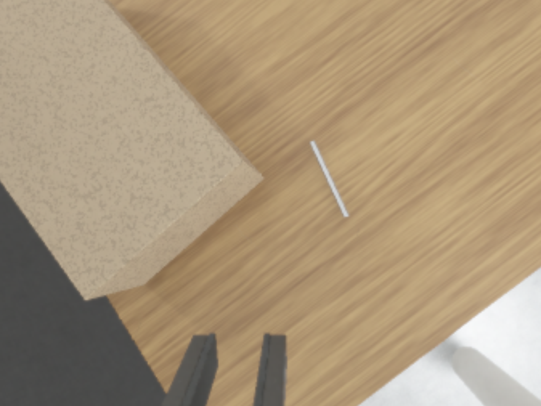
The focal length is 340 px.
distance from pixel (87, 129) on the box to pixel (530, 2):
40.7 centimeters
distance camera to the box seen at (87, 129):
27.7 centimeters
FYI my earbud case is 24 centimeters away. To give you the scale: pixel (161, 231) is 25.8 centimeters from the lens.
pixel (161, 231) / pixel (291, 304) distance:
13.3 centimeters
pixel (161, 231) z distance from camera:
25.8 centimeters
